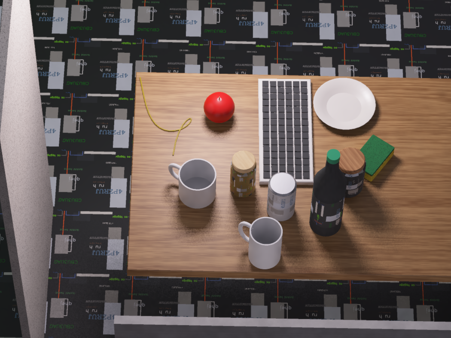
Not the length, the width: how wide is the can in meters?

0.06

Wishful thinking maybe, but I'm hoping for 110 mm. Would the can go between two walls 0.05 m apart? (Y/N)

N

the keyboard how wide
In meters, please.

0.13

